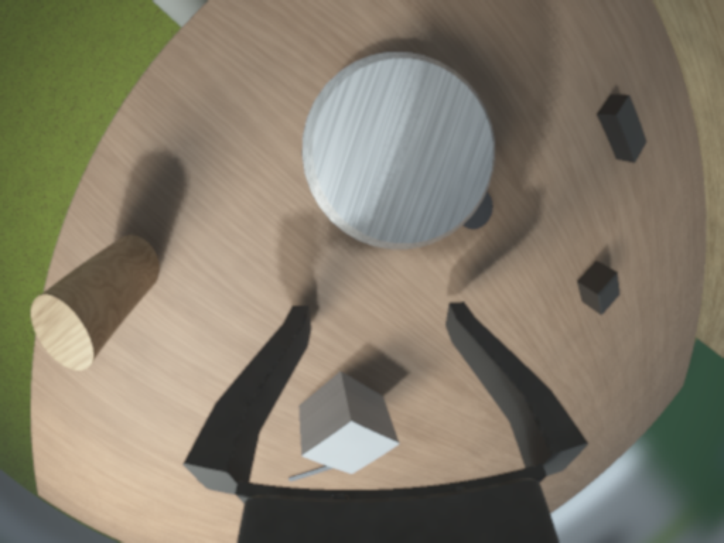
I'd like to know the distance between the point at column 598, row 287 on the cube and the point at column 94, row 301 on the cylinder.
~30.3 centimetres

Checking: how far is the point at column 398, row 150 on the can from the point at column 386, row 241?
~3.7 centimetres

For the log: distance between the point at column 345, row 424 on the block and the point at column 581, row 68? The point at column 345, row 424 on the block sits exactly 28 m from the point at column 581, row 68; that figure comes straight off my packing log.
28 m can't be right. It looks like about 27.7 centimetres.

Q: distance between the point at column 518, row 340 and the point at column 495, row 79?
~18.8 centimetres

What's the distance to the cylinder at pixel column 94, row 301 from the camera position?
~8.5 centimetres

